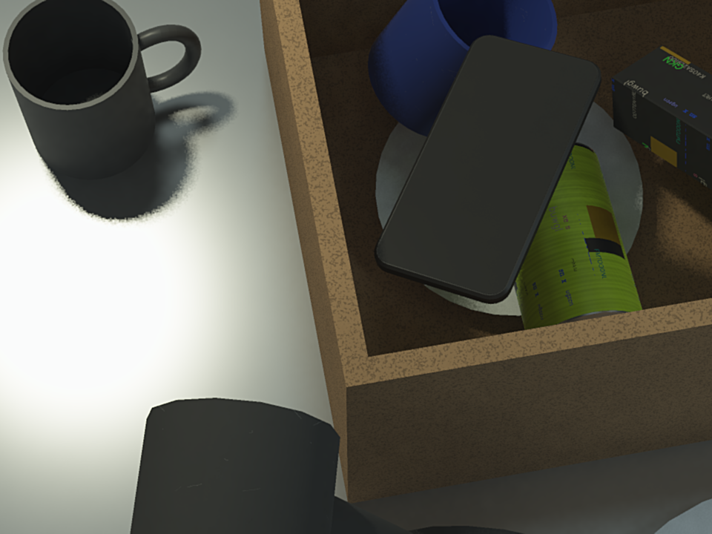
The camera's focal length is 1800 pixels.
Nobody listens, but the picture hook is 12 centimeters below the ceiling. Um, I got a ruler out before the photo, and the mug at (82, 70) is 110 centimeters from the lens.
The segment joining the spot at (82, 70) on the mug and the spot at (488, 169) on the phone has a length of 32 centimeters.
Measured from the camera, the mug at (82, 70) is 110 centimeters away.
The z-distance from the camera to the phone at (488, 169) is 90 centimeters.
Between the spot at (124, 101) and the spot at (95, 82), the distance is 9 centimeters.
